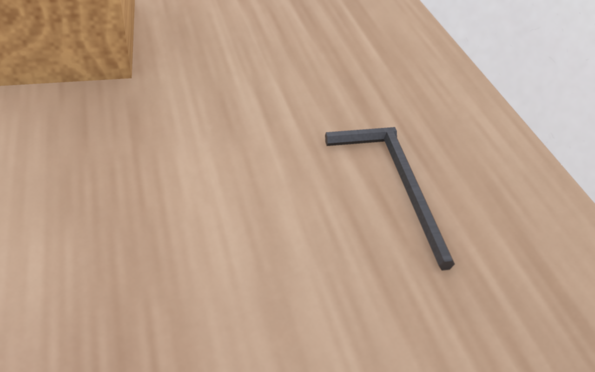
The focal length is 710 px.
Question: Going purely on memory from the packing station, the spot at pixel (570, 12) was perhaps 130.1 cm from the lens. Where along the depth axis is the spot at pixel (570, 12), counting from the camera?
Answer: ~44.4 cm

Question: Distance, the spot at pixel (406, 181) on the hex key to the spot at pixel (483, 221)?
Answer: ~2.6 cm

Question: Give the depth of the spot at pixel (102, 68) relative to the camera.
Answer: ~26.4 cm

